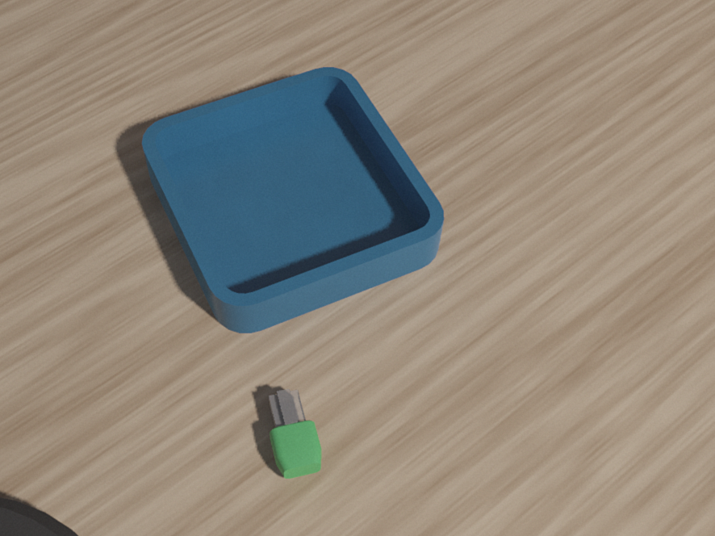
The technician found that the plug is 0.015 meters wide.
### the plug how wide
0.015 meters

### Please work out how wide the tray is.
Approx. 0.092 meters

